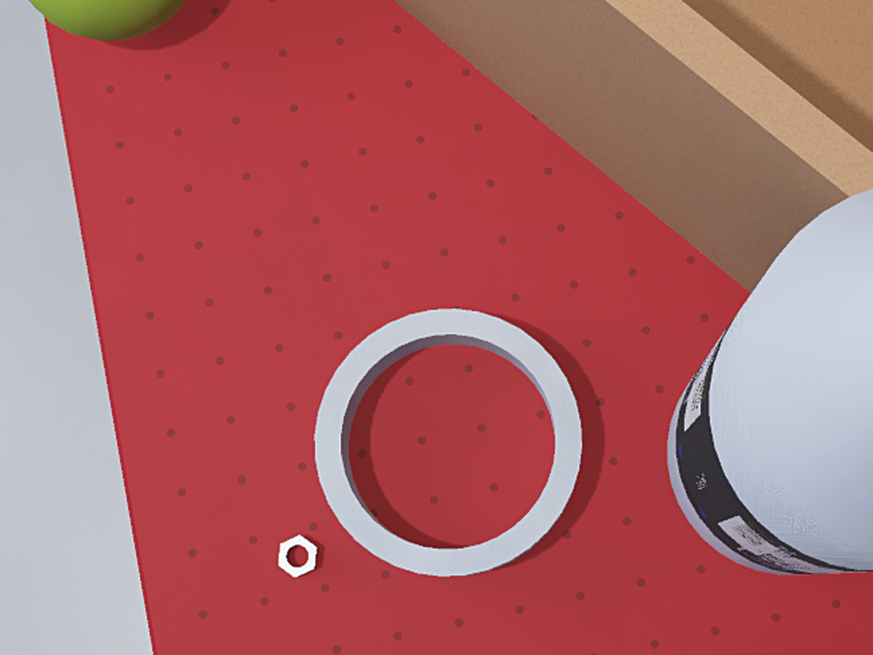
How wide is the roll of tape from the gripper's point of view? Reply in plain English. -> Roughly 94mm.
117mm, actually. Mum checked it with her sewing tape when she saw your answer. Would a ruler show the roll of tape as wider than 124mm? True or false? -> False.
